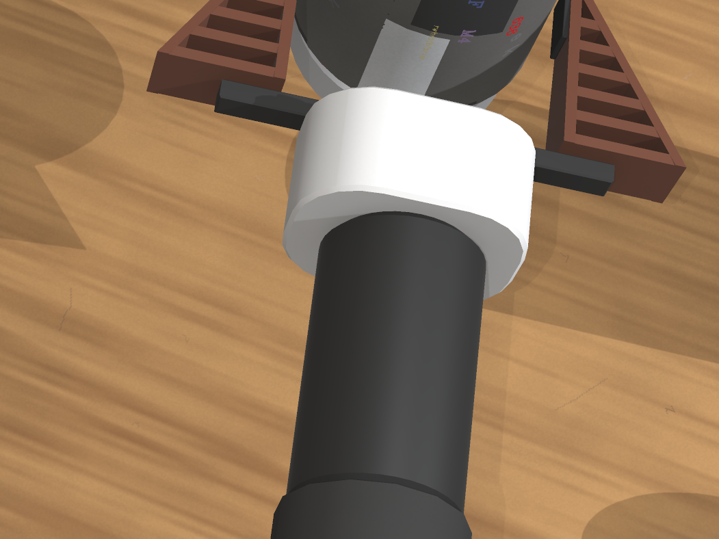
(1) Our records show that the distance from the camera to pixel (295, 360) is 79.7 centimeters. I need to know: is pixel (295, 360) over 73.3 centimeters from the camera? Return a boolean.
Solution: true
